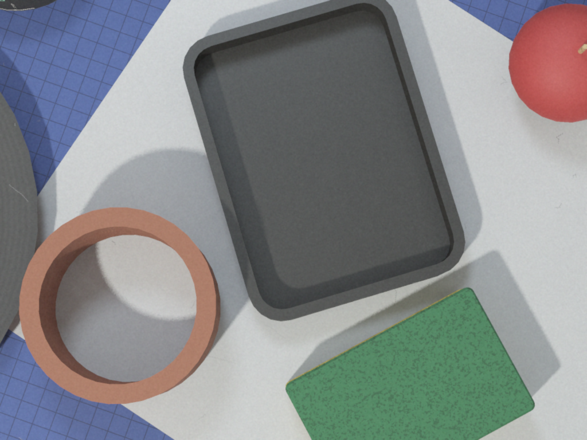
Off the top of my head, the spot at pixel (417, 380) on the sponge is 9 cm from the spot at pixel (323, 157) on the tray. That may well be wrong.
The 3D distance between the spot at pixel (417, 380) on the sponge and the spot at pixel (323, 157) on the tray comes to 13 cm.
